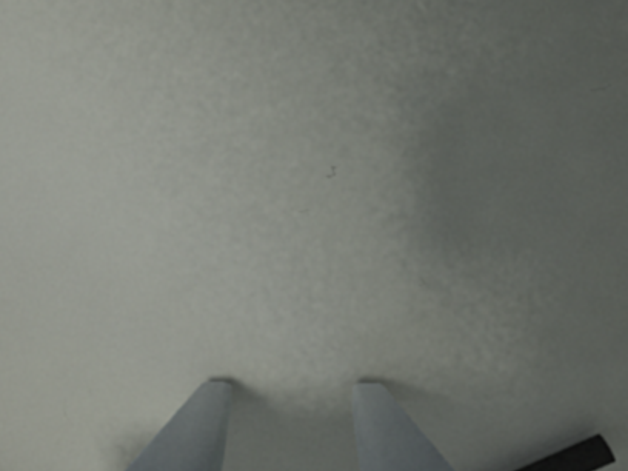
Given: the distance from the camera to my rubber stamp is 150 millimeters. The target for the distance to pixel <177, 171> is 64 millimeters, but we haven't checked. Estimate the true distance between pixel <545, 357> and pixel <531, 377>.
I get 6 millimeters.
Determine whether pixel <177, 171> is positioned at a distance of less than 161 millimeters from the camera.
yes
